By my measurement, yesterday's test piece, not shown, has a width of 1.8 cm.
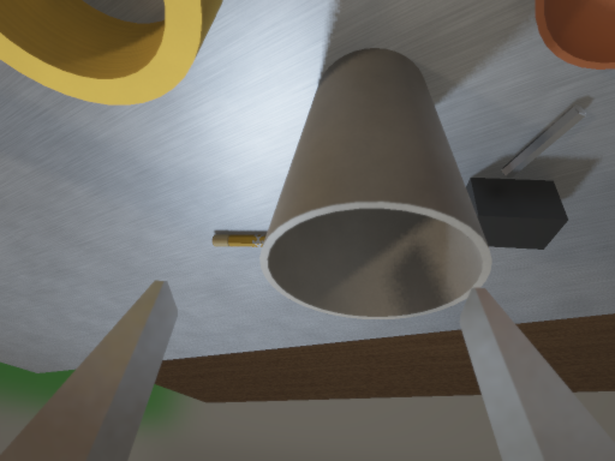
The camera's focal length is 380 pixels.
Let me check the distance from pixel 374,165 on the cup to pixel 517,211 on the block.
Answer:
15.2 cm
